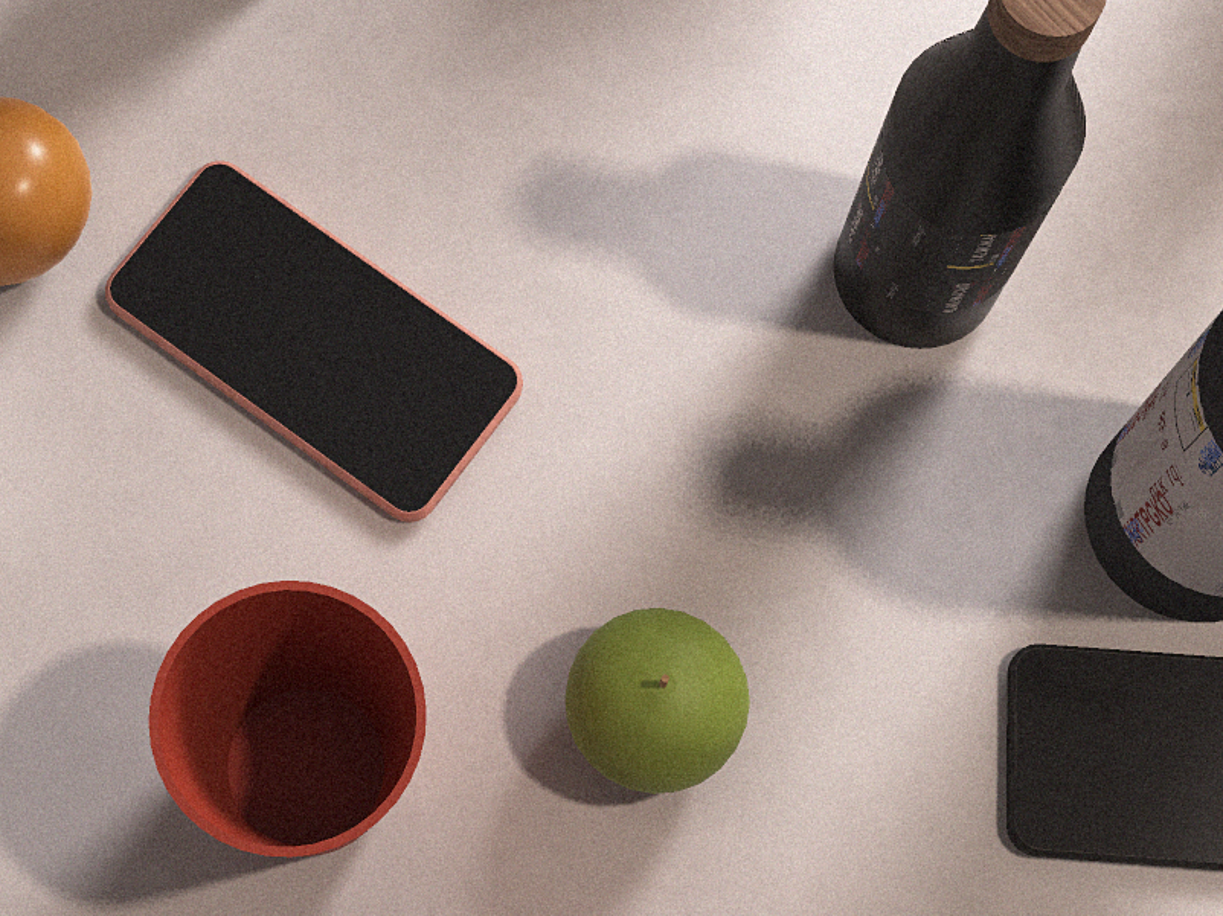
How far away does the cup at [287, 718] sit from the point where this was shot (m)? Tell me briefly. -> 0.887 m or so.
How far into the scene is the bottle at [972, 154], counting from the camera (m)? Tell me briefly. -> Close to 0.785 m.
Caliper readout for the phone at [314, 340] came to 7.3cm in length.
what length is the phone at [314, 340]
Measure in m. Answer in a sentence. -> It's 0.073 m.
